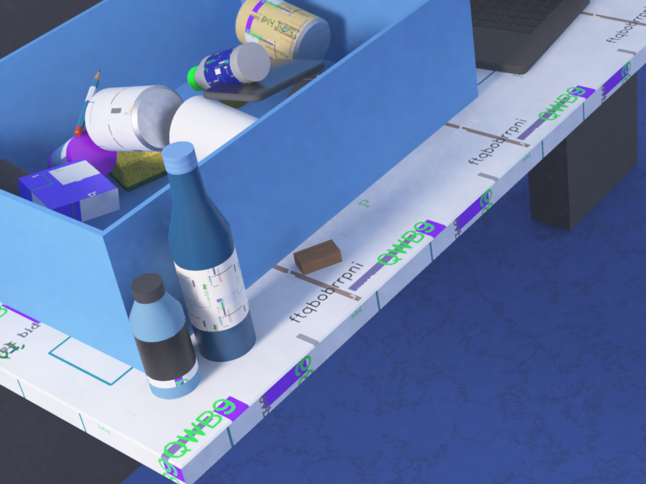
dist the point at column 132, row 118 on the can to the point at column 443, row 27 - 39 cm
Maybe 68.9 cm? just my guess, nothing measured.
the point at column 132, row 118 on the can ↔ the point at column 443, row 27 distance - 39 cm
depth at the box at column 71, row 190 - 135.8 cm
